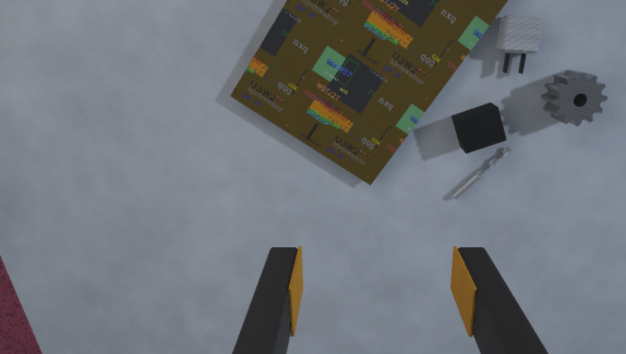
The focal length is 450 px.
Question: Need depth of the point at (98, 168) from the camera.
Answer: Maybe 40.9 cm.

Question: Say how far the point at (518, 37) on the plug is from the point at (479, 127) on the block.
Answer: Around 7.4 cm, point to point.

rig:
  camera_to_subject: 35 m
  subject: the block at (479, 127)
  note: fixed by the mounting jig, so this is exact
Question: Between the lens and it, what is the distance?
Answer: Roughly 34.9 cm. The 35 m figure must have the wrong number or unit.

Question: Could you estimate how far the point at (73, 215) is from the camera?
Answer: Its depth is about 42.7 cm.

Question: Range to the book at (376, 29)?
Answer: It's roughly 34 cm from the lens.

